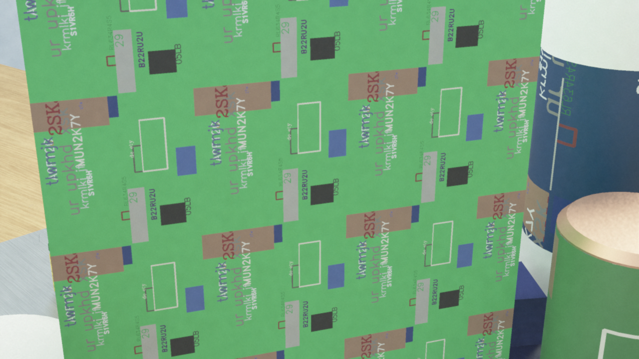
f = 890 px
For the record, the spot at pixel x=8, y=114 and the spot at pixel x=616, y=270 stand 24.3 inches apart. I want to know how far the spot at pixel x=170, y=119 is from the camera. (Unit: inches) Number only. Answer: 12.4
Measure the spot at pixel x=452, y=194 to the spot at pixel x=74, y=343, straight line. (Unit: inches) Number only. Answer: 6.3
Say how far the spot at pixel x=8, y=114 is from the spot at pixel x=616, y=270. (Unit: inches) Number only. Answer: 24.3
